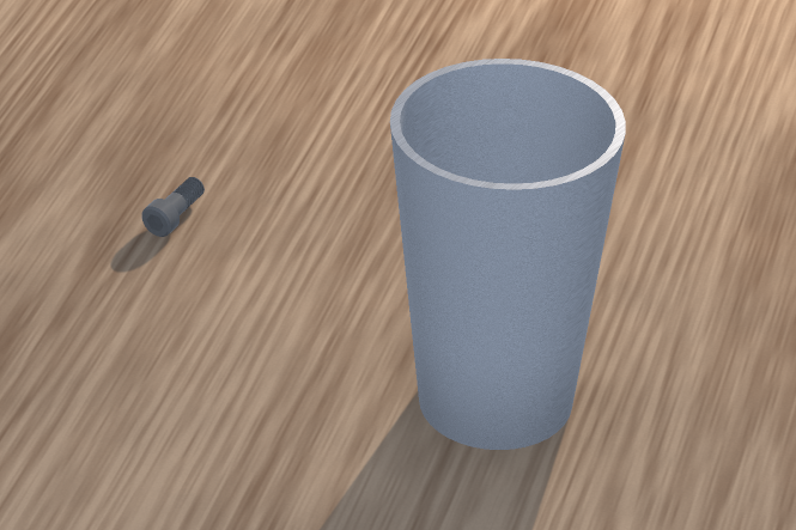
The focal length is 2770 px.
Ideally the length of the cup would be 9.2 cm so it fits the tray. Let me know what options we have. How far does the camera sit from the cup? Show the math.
Actual size: about 12.2 cm
Edge pixels: (447, 437), (520, 60)
Size in the image = sqrt((520 - 447)^2 + (437 - 60)^2) = 384 px
Depth = focal length * actual size / size in the image = 2770 * 12.2 / 384 = 88.0 cm
